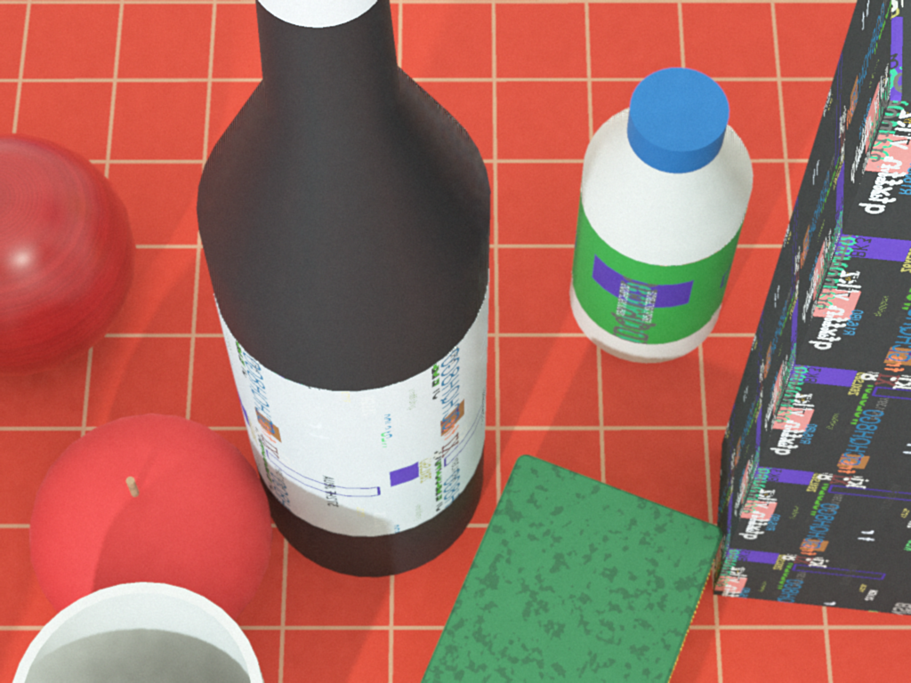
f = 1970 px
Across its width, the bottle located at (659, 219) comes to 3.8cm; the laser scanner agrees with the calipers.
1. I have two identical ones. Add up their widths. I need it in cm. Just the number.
7.6
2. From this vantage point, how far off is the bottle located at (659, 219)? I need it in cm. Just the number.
44.3
